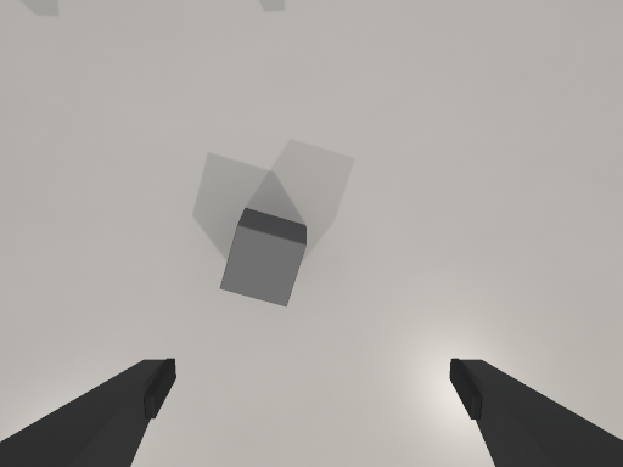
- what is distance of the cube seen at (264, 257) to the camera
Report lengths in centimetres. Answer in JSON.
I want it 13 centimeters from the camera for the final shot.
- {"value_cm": 21.1}
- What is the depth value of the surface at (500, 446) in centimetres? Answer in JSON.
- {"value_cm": 10.5}
